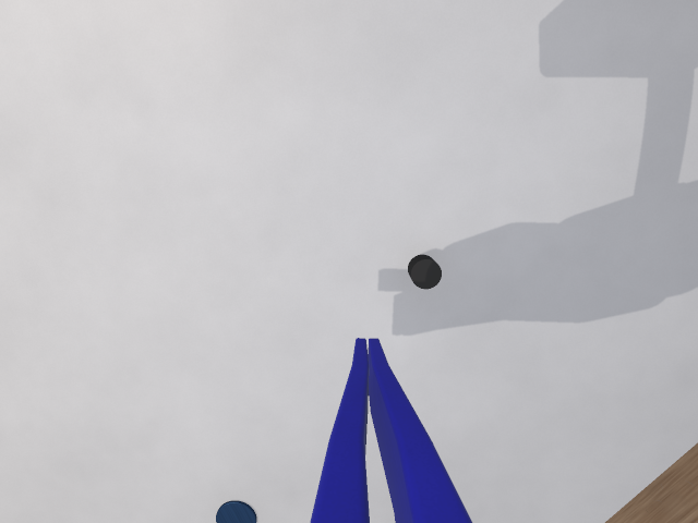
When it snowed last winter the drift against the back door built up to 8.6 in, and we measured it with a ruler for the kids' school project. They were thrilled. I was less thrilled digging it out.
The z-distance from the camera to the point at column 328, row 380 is 8.7 in.
